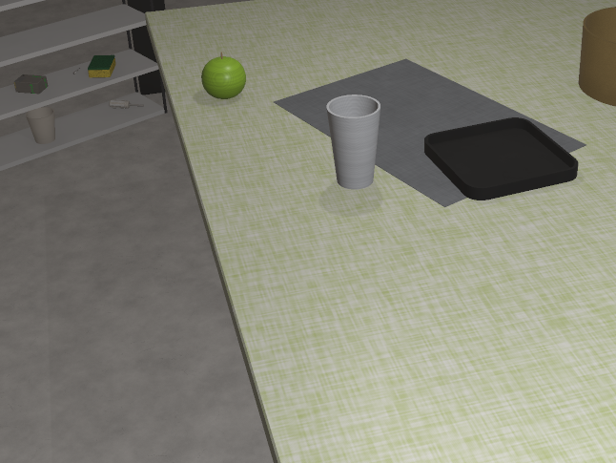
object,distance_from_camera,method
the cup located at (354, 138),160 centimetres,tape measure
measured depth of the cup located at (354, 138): 160 centimetres.
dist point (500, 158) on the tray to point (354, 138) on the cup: 29.3 centimetres.
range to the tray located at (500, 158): 172.2 centimetres.
